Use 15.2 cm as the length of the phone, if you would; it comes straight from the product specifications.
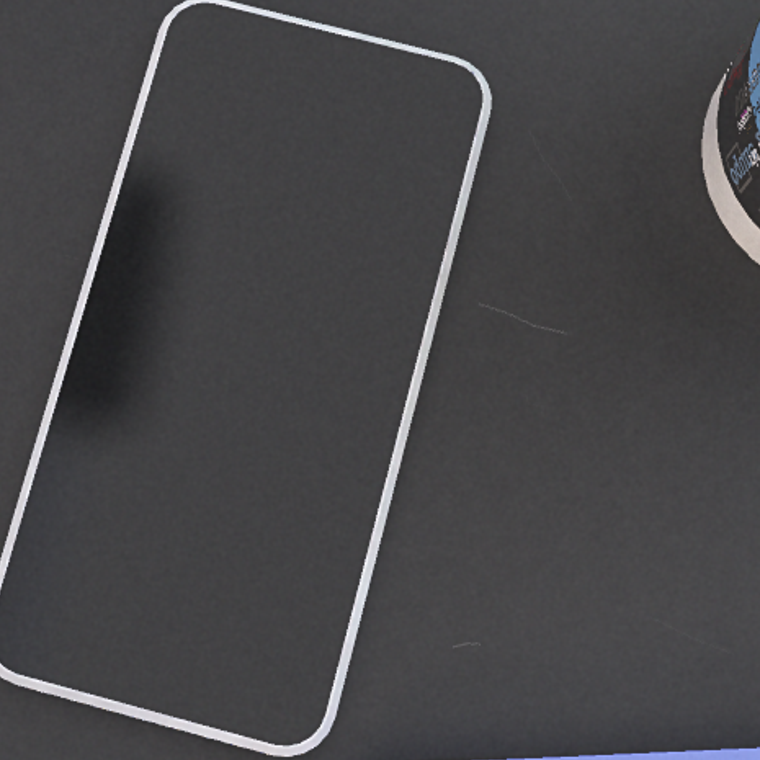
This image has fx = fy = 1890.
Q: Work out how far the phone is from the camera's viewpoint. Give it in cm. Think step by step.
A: Physical span ≈ 15.2 cm (given)
Edges: (144, 720), (333, 28)
Apparent span = sqrt((333 - 144)^2 + (720 - 28)^2) = 717 px
Distance = focal length * physical span / apparent span = 1890 * 15.2 / 717 = 40.1 cm
